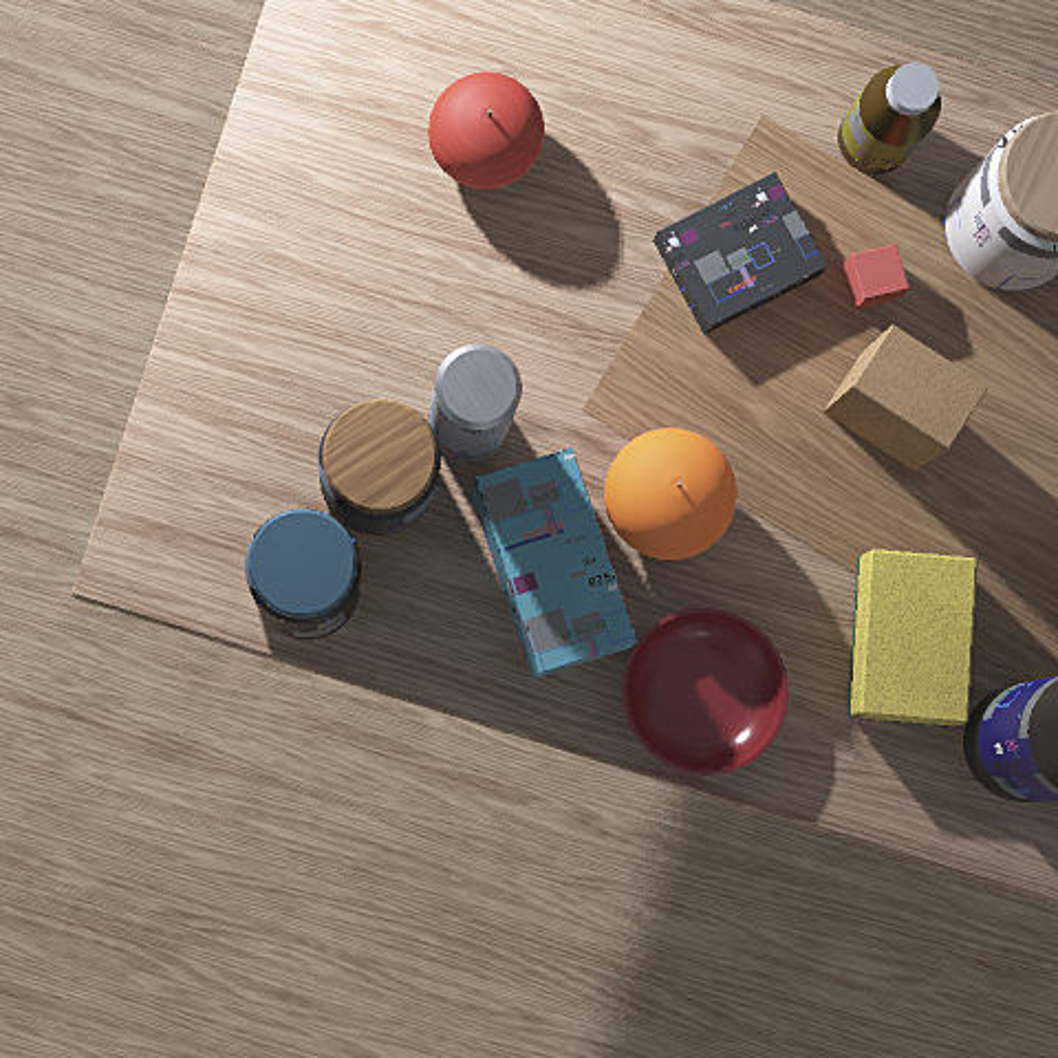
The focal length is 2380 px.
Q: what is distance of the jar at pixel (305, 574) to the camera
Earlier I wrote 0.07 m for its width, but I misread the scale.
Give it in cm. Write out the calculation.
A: Real size ≈ 6.8 cm
Opposite edges: (245, 574), (360, 574)
Size in pixels = 360 - 245 = 115 px
Distance = focal length · real size / size in pixels = 2380 · 6.8 / 115 = 140.7 cm
